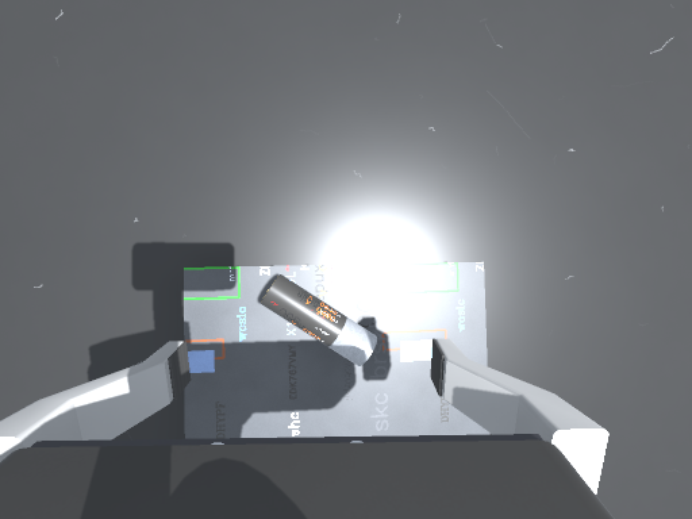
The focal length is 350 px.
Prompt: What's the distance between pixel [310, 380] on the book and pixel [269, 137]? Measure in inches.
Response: 6.3 inches.

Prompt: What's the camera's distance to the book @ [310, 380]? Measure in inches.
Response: 8.5 inches.

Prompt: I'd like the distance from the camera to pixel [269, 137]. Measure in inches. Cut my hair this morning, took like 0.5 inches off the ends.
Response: 9 inches.

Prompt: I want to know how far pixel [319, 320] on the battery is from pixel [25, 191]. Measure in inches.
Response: 7.7 inches.

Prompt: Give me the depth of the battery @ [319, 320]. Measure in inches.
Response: 7.8 inches.

